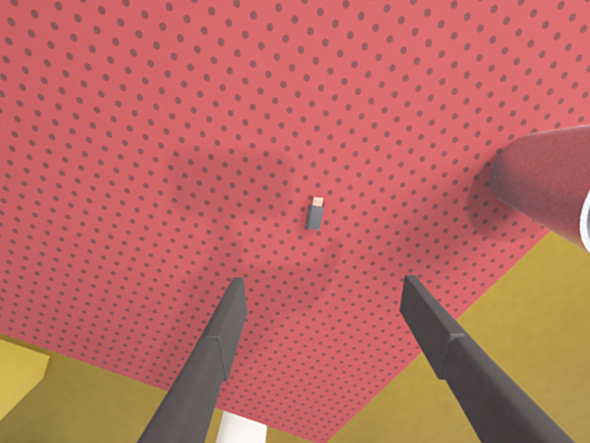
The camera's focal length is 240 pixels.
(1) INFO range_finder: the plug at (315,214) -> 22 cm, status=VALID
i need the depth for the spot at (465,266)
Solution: 25 cm.
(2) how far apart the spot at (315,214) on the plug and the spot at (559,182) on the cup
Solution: 16.3 cm.
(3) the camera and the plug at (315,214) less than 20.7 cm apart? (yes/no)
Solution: No.
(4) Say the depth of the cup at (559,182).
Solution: 14.9 cm.
